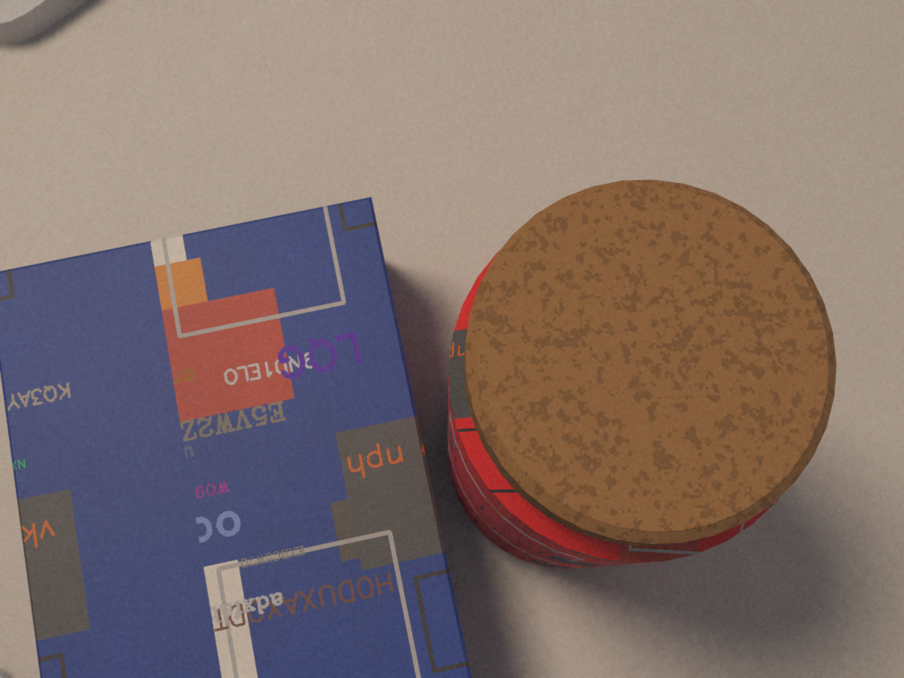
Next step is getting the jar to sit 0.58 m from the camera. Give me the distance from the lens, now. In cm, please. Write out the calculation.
Physical size ≈ 6.9 cm
Edges: (448, 374), (835, 374)
Apparent size = 835 - 448 = 387 px
Focal length ≈ 1120 px
Depth = focal length * physical size / apparent size = 1120 * 6.9 / 387 = 20.0 cm
